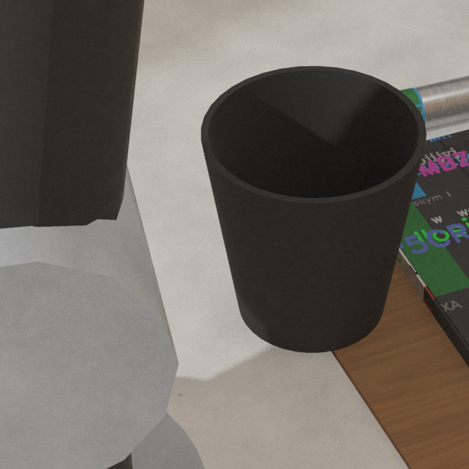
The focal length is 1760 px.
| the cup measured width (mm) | 80 |
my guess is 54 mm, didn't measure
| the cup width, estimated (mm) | 80 |
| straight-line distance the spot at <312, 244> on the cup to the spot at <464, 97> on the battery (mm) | 190 |
